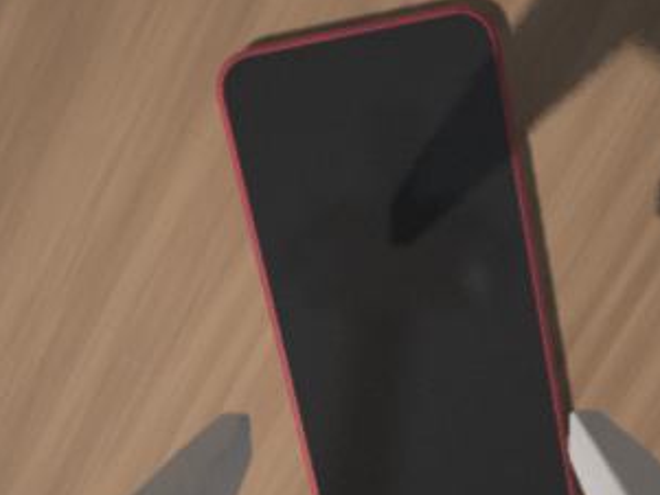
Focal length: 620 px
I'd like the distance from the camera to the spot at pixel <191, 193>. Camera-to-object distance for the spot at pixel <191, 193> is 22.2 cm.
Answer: 22.2 cm.
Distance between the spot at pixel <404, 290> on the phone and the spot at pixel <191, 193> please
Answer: 8.1 cm.
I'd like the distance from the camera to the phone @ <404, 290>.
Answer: 20.9 cm.
